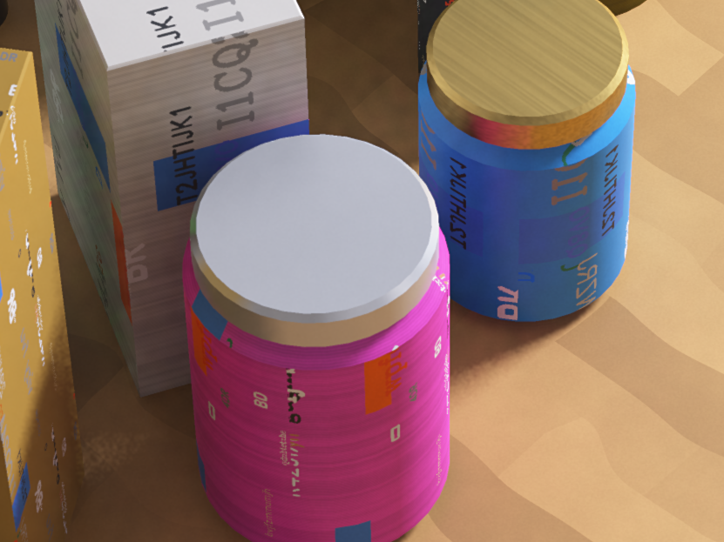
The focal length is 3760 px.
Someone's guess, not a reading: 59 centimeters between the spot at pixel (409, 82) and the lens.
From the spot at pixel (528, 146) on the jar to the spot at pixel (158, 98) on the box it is 12.5 centimeters.
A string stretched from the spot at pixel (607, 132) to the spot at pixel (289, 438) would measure 14.8 centimeters.
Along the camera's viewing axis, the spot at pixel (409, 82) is 131.6 centimeters out.
